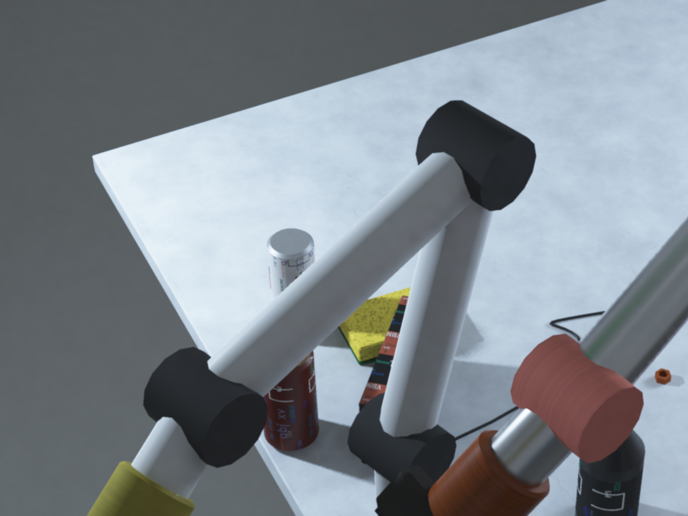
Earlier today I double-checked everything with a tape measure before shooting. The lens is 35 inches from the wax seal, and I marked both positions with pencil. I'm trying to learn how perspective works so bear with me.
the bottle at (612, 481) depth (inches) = 63.3
